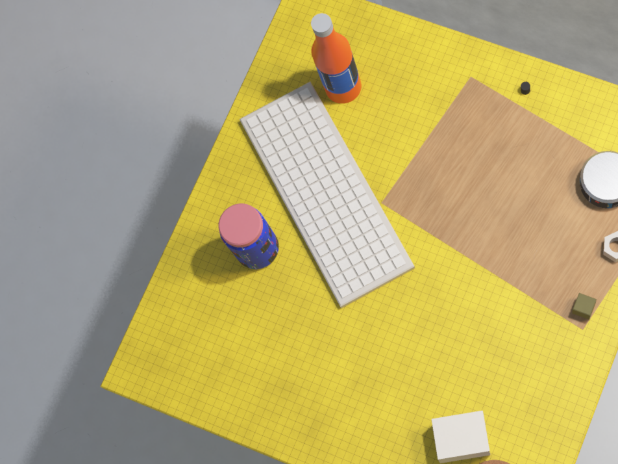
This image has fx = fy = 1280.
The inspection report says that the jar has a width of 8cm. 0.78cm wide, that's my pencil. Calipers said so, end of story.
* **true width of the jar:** 8cm
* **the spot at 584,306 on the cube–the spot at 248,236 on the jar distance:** 60cm
